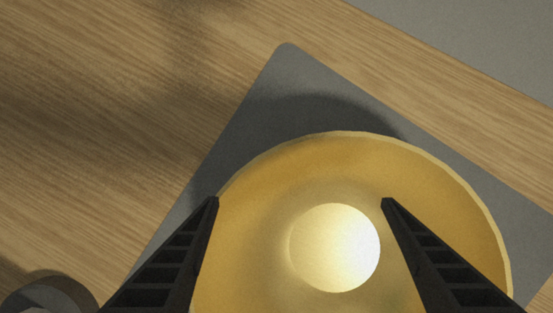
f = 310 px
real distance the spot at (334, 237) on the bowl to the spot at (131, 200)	188 millimeters.
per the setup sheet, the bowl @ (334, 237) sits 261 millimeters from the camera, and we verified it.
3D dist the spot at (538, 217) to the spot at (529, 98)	98 millimeters.
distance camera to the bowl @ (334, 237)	261 millimeters.
